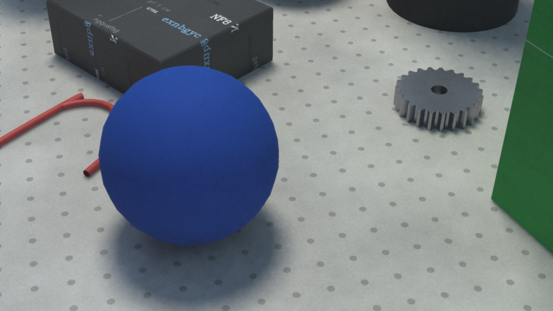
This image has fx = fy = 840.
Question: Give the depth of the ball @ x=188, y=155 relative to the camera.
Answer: approx. 27.9 centimeters

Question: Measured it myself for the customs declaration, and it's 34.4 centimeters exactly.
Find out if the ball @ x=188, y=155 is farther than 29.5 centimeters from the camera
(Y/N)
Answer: Y

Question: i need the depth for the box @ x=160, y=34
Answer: approx. 48 centimeters

